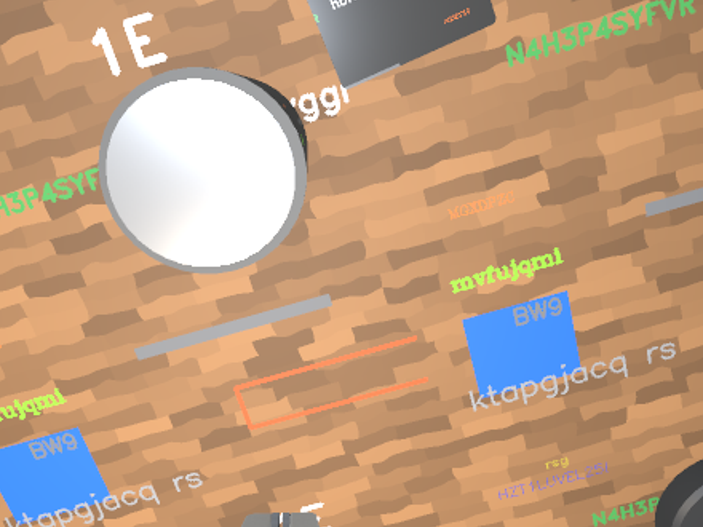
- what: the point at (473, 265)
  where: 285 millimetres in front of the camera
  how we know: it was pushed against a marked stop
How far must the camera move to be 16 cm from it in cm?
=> 12.5 cm
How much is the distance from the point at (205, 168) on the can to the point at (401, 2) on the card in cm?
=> 13.3 cm
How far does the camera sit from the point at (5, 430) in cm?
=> 29.3 cm
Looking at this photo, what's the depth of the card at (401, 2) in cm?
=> 24.7 cm
